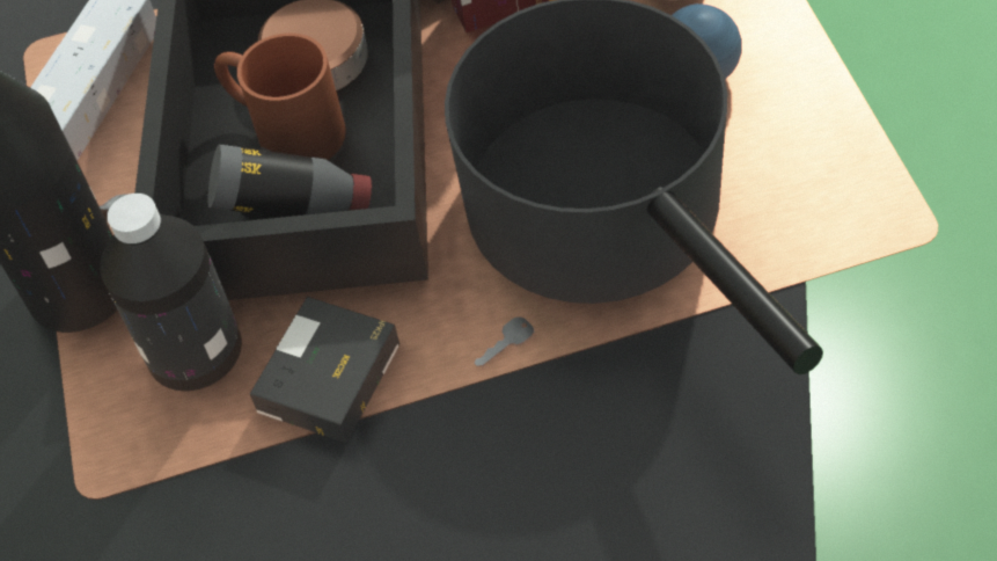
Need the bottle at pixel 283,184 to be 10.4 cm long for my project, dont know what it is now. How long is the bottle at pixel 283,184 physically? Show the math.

Distance from the camera ≈ 109.8 cm
Edge pixels: (210, 175), (369, 196)
Span in pixels = √((369 - 210)² + (196 - 175)²) = 160 px
Focal length ≈ 1530 px
Physical span = distance from the camera × span in pixels / focal length = 109.8 × 160 / 1530 = 11.5 cm
